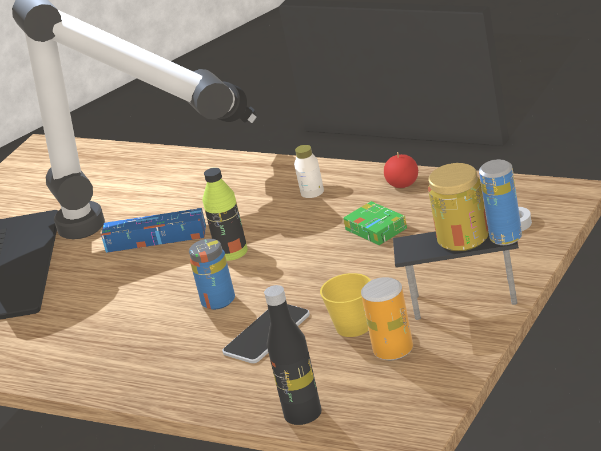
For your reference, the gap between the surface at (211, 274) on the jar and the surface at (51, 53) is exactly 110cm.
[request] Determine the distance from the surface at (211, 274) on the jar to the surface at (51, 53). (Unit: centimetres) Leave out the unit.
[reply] 110
